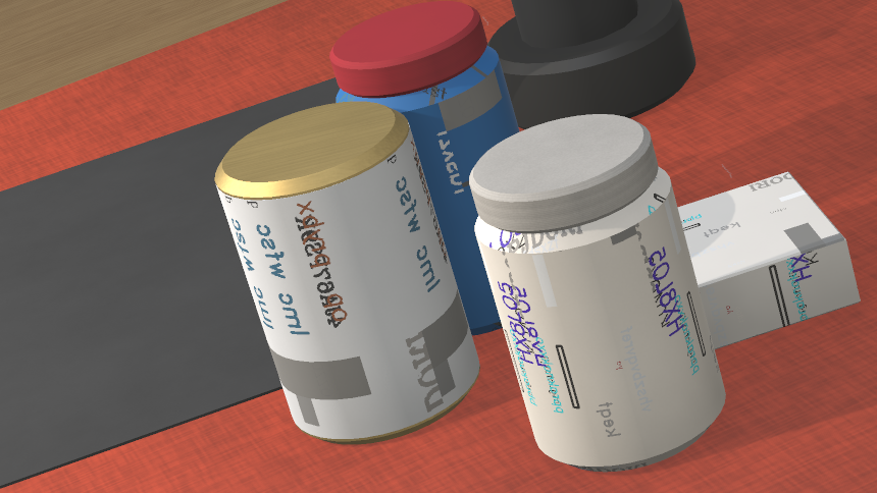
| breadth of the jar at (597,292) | 67 mm |
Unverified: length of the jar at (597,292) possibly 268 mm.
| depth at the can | 966 mm |
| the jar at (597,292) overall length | 122 mm |
